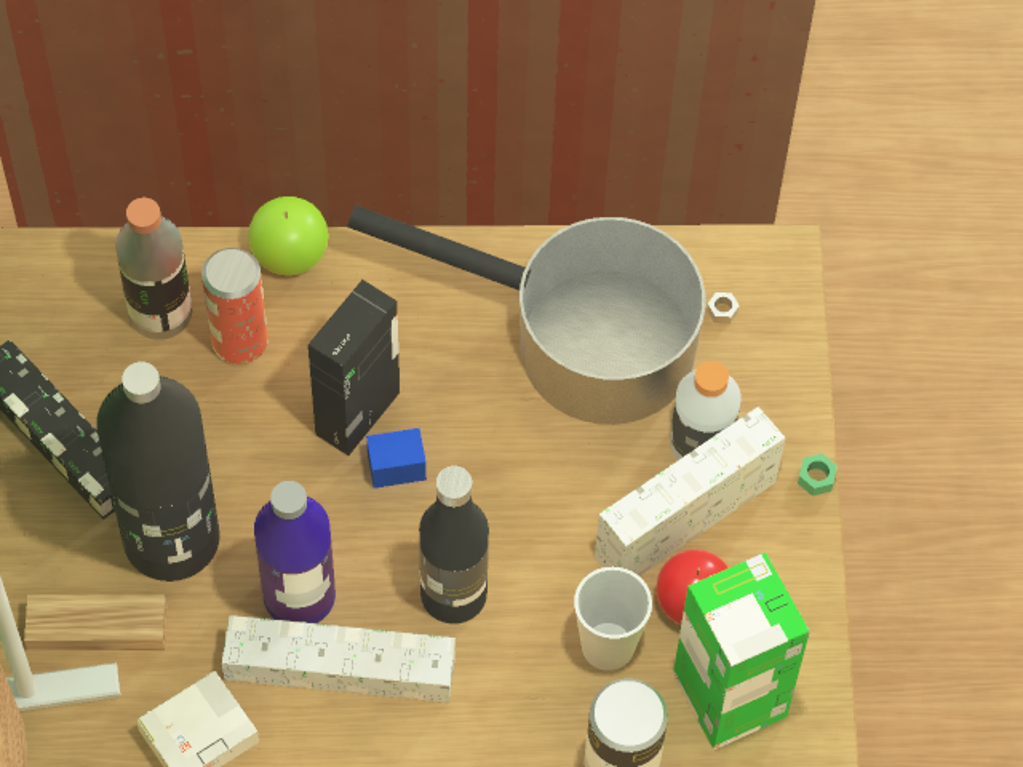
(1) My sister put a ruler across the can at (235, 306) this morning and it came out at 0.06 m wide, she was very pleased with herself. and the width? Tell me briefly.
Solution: The can at (235, 306) measures 0.06 m across.
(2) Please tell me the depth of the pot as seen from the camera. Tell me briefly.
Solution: The camera sees the pot at a depth of 3.33 m.
